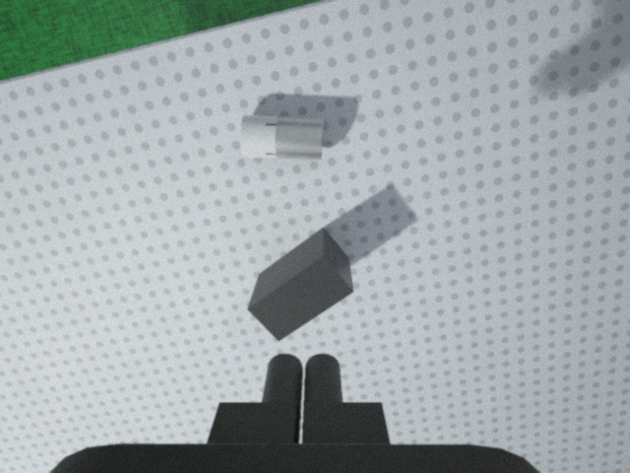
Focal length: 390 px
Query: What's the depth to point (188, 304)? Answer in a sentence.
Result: In camera coordinates, point (188, 304) has a depth of 313 mm.
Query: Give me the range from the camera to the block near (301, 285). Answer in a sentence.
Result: The block near (301, 285) sits 247 mm from the camera.
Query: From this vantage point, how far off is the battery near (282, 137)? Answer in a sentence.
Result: The camera sees the battery near (282, 137) at a depth of 238 mm.
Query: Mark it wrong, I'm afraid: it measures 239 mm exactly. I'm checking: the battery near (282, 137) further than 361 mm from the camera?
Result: No.
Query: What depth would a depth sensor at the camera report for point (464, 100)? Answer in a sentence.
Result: Point (464, 100) sits 253 mm from the camera.
